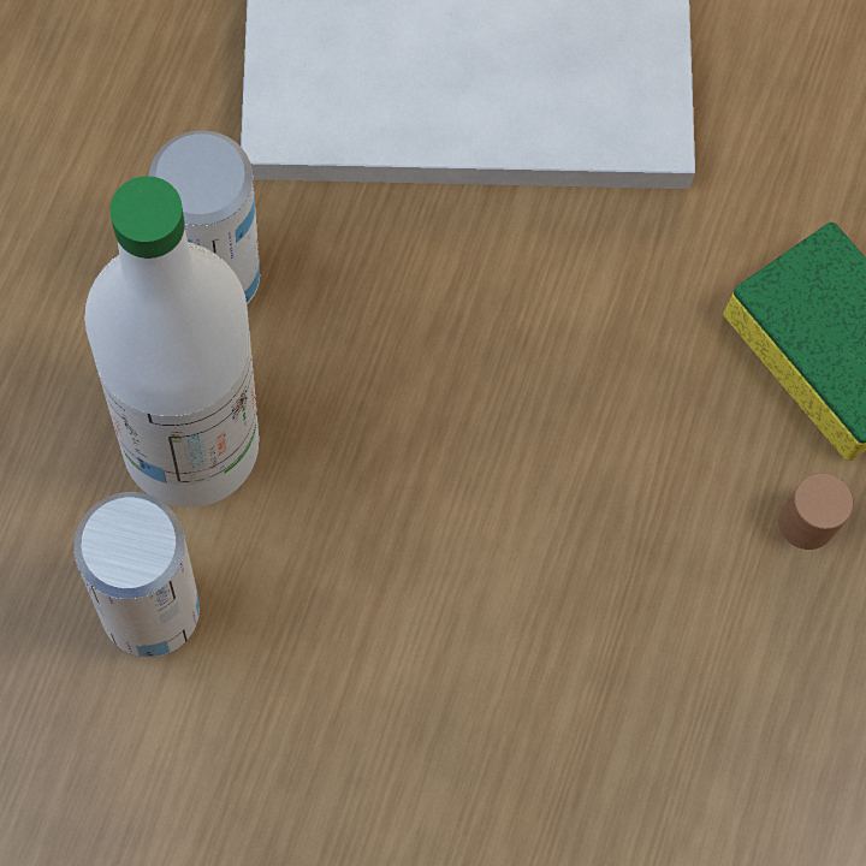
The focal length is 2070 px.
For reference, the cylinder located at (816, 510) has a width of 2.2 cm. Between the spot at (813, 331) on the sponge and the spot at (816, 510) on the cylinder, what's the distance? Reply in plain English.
7.7 cm
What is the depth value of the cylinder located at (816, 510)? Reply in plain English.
The depth is 80.6 cm.
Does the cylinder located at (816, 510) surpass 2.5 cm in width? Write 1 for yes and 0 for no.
0
